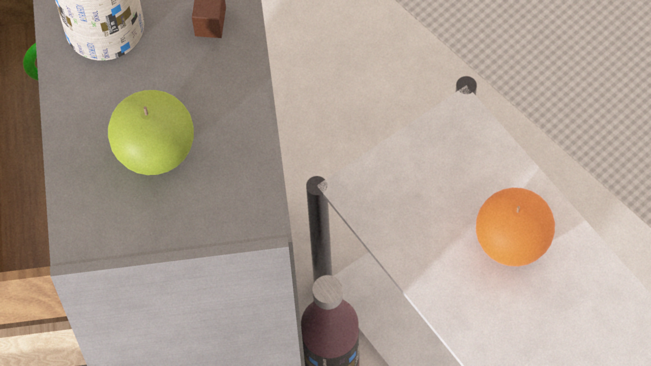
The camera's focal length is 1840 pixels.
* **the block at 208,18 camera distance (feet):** 4.9
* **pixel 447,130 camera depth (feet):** 6.1
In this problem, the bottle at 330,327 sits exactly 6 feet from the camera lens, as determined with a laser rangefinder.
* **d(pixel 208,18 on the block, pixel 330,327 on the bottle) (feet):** 1.5
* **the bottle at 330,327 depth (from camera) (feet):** 6
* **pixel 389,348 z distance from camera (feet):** 6.5
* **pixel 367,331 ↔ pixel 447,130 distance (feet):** 0.9
